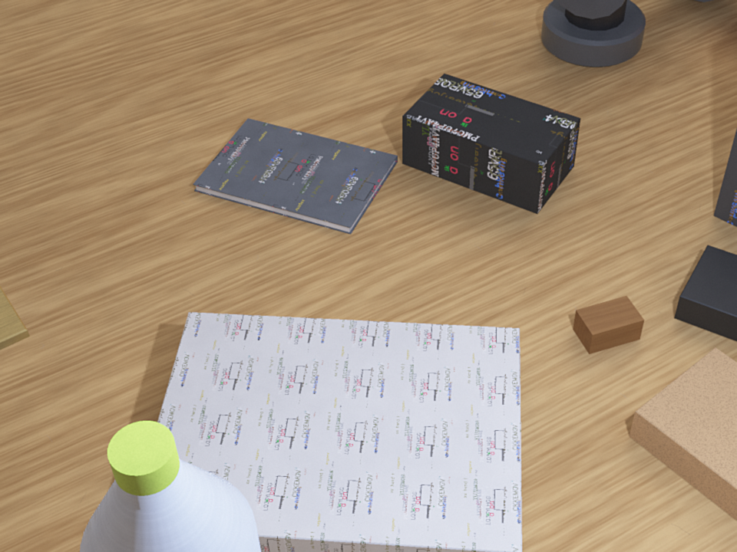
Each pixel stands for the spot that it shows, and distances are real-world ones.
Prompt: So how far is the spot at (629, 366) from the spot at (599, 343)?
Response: 32 millimeters.

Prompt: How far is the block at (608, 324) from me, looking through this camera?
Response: 916 millimeters.

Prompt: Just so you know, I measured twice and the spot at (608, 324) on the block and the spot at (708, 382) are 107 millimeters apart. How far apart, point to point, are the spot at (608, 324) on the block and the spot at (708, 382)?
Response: 107 millimeters.

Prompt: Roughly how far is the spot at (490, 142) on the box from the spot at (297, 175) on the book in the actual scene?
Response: 215 millimeters.

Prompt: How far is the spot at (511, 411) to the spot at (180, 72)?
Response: 686 millimeters.

